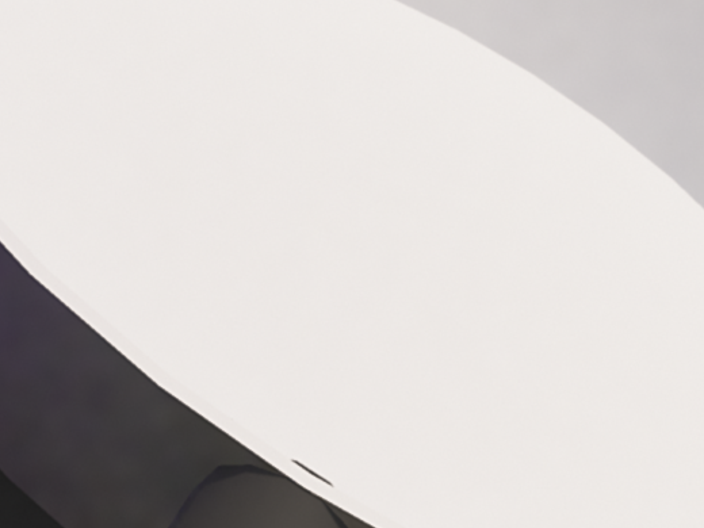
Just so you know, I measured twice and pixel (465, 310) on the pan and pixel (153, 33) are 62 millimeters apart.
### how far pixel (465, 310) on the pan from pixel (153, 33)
62 millimeters

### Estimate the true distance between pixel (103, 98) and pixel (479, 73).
81 millimeters

